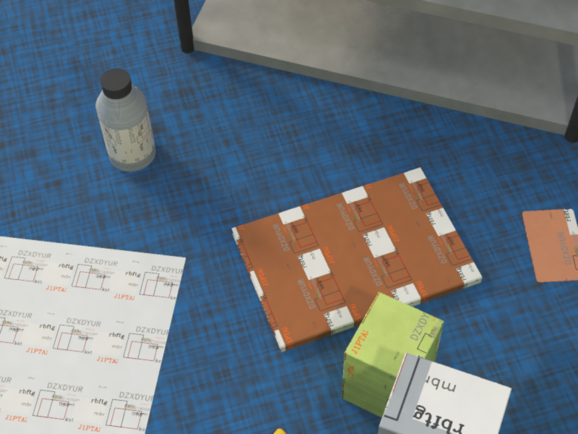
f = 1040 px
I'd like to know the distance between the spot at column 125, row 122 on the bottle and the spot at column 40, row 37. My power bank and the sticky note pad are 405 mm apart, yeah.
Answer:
254 mm
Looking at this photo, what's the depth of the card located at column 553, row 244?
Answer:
1063 mm
